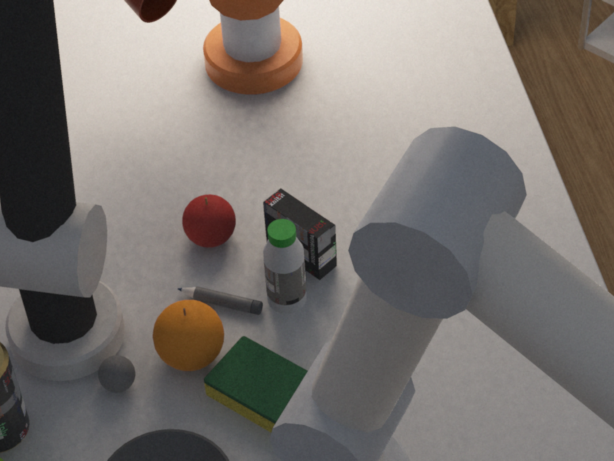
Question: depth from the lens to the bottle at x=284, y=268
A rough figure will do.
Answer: 154cm

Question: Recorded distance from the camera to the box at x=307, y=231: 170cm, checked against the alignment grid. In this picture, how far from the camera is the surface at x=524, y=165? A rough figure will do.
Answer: 186cm

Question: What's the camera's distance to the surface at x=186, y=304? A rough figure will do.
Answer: 164cm

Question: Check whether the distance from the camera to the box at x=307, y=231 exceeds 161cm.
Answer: yep

